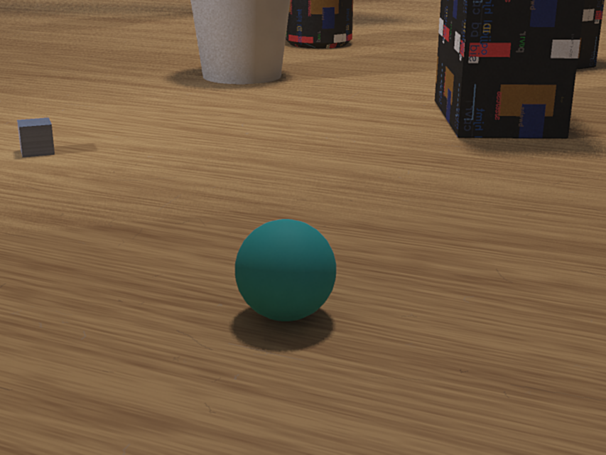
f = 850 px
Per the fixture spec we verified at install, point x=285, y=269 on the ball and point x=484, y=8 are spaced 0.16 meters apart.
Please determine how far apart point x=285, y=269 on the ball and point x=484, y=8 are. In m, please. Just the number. 0.16
